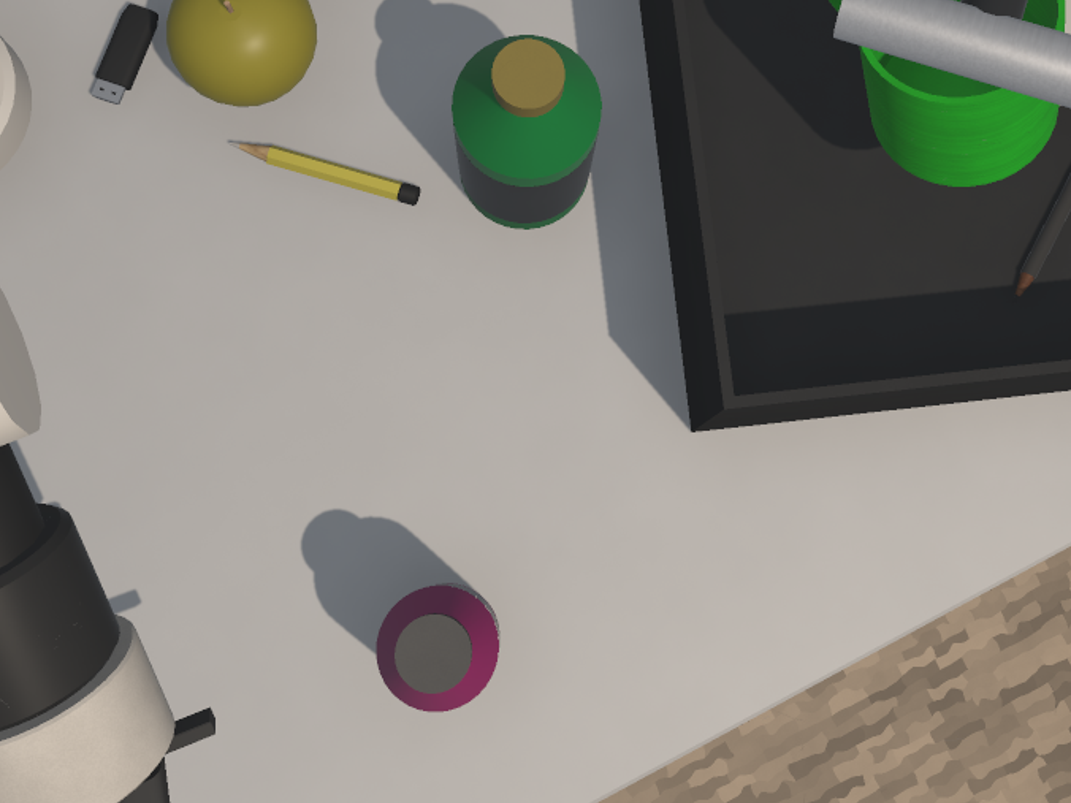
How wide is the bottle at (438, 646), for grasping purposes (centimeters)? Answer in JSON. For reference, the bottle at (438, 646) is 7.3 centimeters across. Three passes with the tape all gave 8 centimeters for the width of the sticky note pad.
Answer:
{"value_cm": 7.3}
